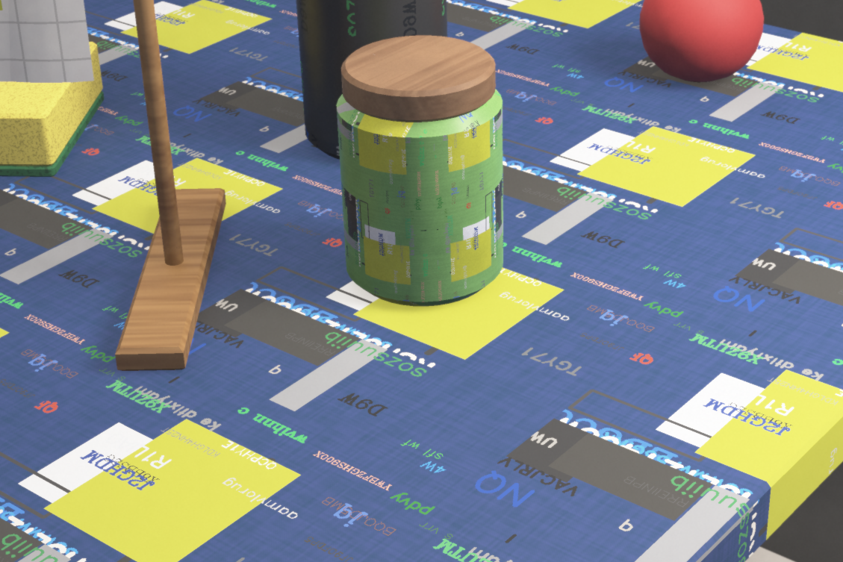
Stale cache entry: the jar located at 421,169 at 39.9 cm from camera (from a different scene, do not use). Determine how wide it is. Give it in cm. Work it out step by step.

Distance ~ 75.3 cm
Endpoints: (340, 171), (501, 170)
Apparent span = sqrt((501 - 340)**2 + (171 - 170)**2) = 161 px
Focal length ~ 1650 px
True span = distance * apparent span / focal length = 75.3 * 161 / 1650 = 7.3 cm
